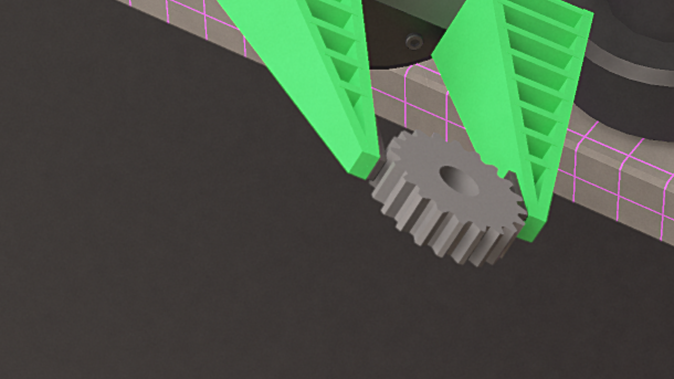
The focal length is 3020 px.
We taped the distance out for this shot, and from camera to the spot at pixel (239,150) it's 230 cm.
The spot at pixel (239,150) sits 230 cm from the camera.
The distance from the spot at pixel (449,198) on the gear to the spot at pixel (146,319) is 148.9 cm.
